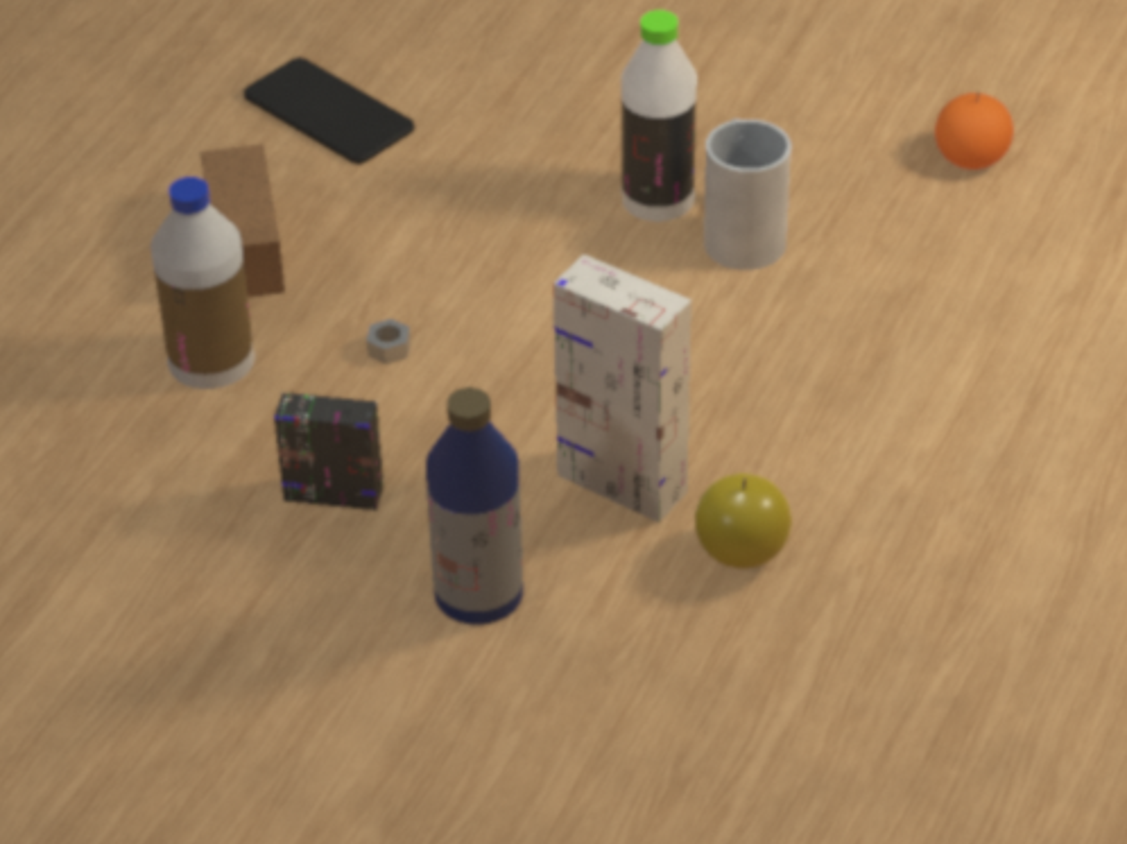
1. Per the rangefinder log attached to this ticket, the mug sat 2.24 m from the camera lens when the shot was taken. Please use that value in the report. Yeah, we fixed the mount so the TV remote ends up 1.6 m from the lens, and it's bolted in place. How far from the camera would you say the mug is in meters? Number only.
2.24
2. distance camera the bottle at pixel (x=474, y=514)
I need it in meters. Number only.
1.95
